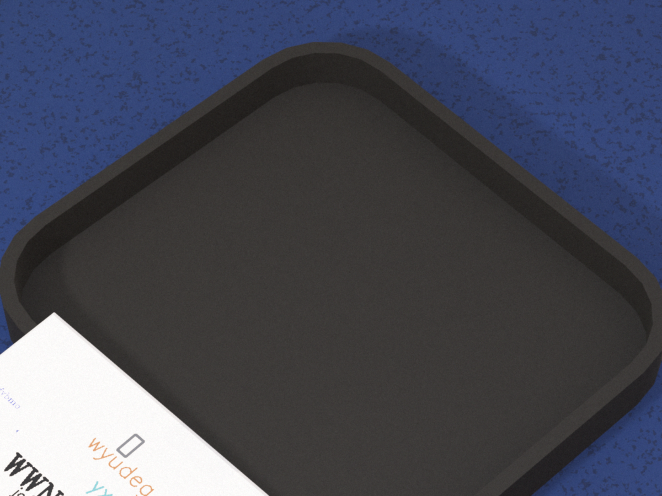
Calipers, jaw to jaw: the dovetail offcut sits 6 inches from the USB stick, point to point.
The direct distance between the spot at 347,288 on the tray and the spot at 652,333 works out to 4 inches.
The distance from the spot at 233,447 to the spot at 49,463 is 13 inches.
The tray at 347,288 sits 28 inches from the camera.
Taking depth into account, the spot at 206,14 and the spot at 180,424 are 18 inches apart.
